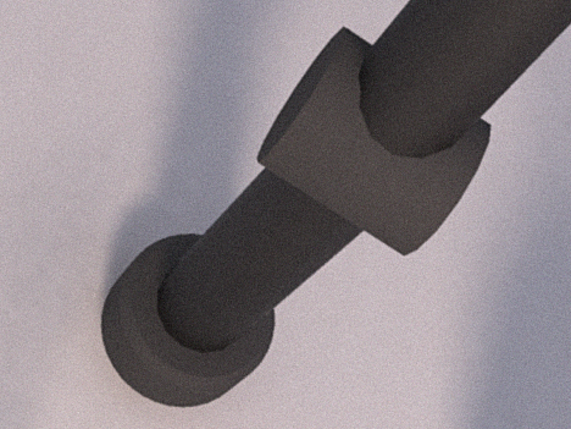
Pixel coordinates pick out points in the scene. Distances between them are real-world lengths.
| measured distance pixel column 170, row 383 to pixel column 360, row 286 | 0.13 m |
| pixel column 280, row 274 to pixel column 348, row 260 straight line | 0.17 m |
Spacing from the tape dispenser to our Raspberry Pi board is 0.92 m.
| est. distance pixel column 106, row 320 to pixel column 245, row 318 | 0.08 m |
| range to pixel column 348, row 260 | 0.66 m |
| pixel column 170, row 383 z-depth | 0.57 m |
